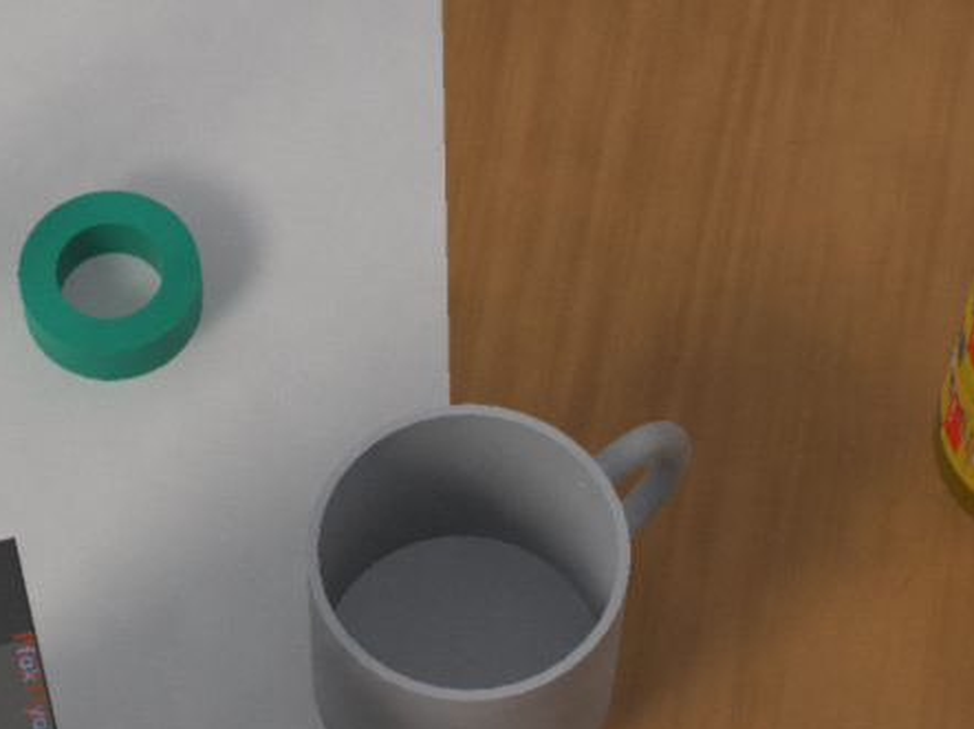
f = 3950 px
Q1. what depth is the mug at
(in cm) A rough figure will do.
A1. 114 cm

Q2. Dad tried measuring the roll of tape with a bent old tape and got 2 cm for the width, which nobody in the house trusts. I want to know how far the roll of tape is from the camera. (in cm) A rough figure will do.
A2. 118 cm

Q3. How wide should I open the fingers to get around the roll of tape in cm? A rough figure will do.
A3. 5 cm

